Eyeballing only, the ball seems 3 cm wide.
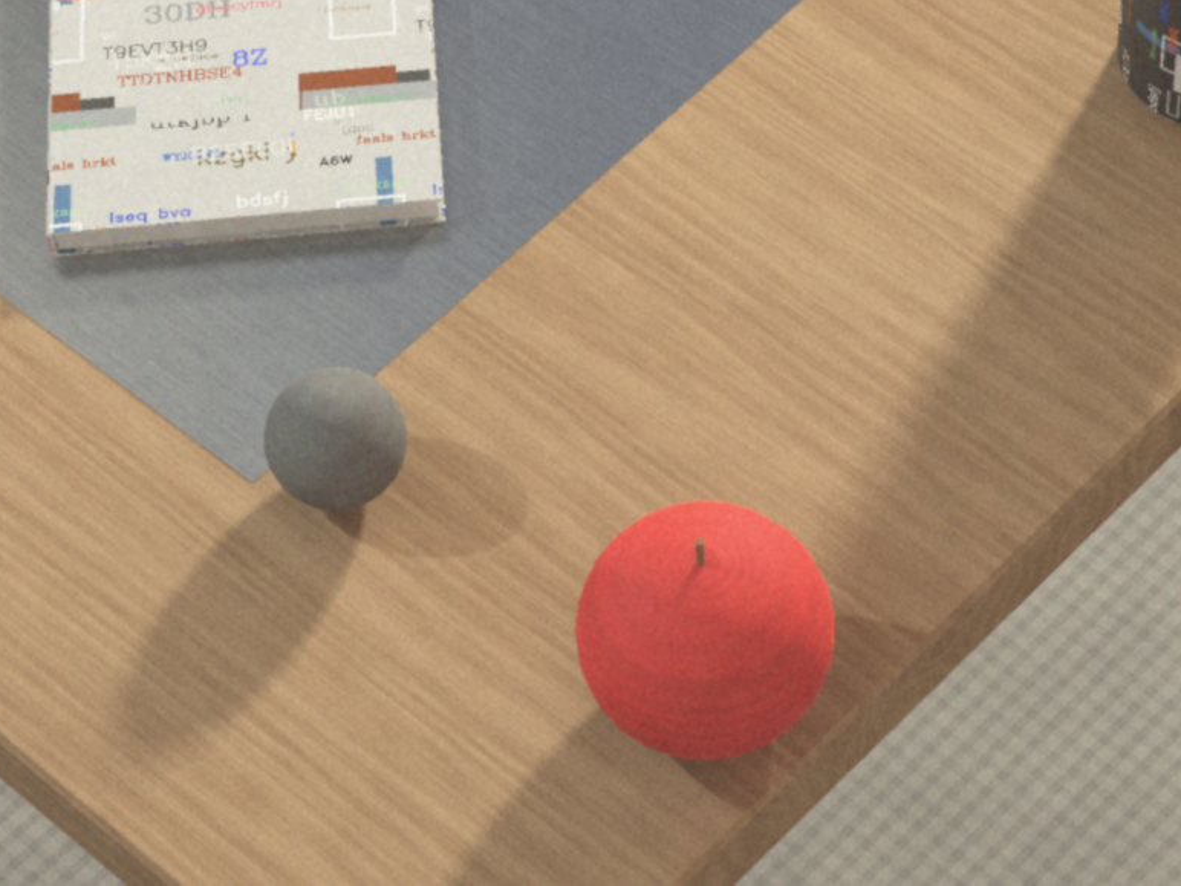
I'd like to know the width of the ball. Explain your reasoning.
Distance from the camera ≈ 127.2 cm
Opposite edges: (263, 439), (406, 439)
Size in pixels = 406 − 263 = 143 px
Focal length ≈ 4300 px
True size = distance from the camera × size in pixels ÷ focal length = 127.2 × 143 ÷ 4300 = 4.2 cm
